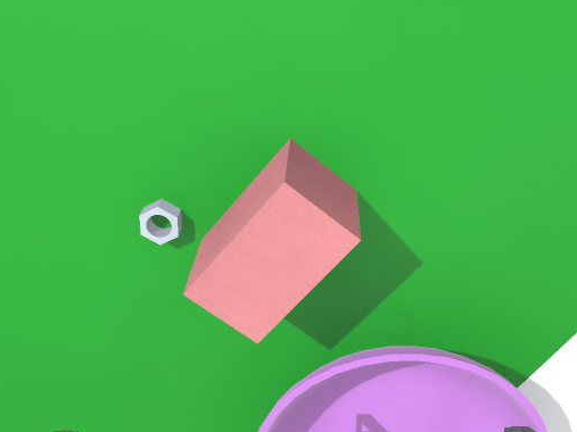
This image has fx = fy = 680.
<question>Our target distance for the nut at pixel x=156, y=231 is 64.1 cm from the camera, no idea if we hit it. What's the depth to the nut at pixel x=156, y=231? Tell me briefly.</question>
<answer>About 24.1 cm.</answer>
